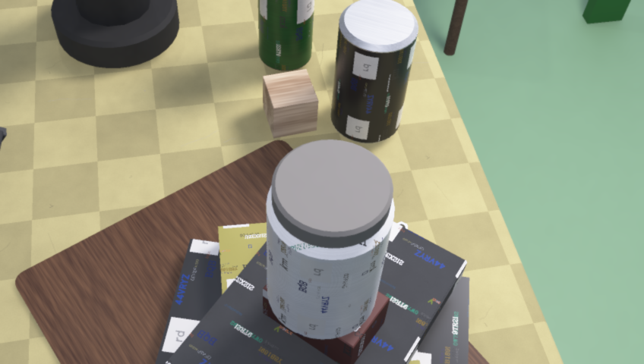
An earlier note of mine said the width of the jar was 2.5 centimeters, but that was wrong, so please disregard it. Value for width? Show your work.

Depth ≈ 43.2 cm
Edge pixels: (266, 239), (388, 239)
Size in the image = 388 - 266 = 122 px
Focal length ≈ 780 px
Real size = depth · size in the image / focal length = 43.2 · 122 / 780 = 6.8 cm
